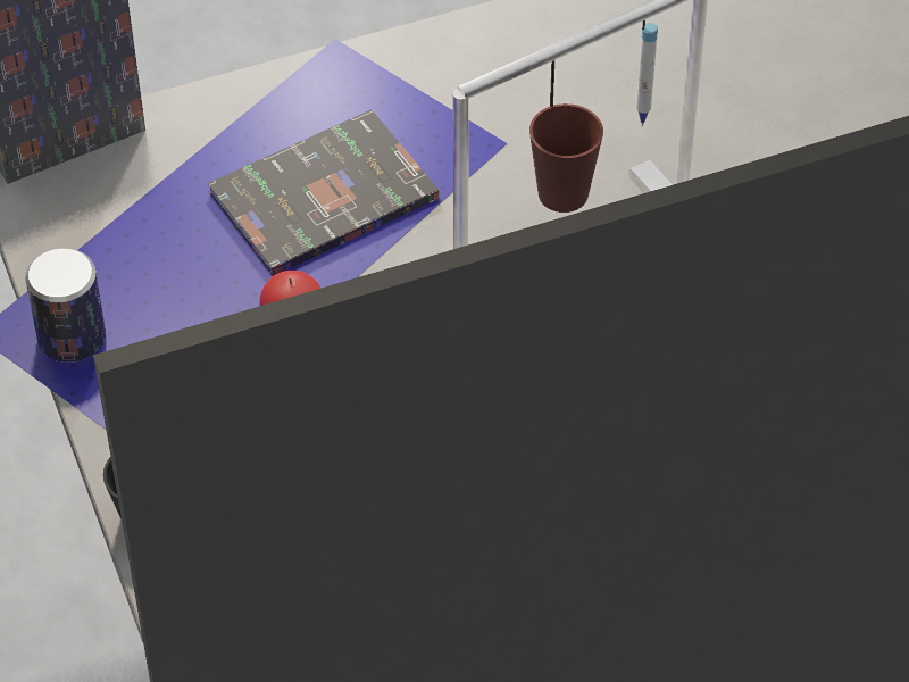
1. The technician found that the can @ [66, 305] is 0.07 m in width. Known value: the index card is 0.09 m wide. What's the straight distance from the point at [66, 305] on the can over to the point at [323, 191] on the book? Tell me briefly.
I get 0.35 m.
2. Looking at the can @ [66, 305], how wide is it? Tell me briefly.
0.07 m wide.
